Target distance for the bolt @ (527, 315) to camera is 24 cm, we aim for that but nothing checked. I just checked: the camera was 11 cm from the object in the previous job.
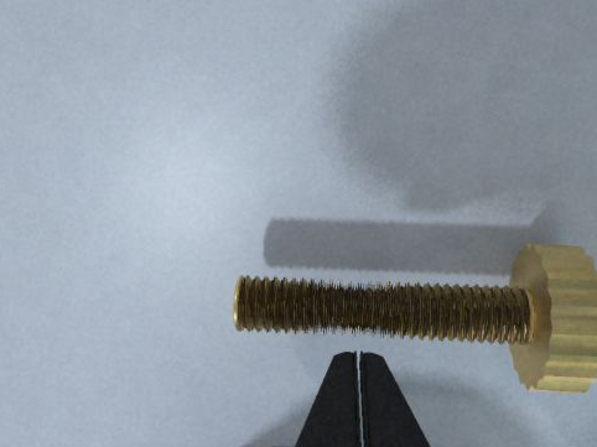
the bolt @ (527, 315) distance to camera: 14.1 cm
